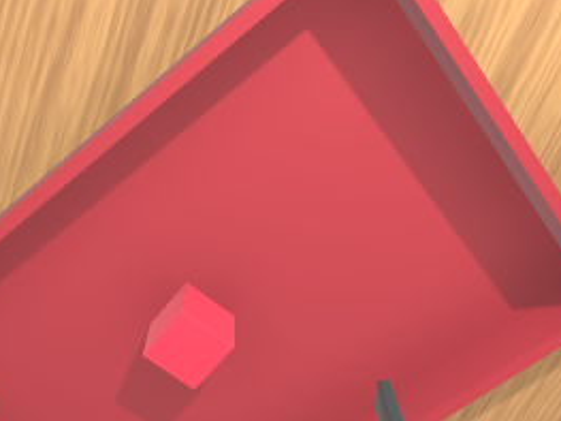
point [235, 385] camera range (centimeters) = 32.7
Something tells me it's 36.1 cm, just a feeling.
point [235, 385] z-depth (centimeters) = 32.7
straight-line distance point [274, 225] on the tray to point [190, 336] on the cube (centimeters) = 6.2
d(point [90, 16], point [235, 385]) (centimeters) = 18.4
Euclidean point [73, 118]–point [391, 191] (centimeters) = 14.1
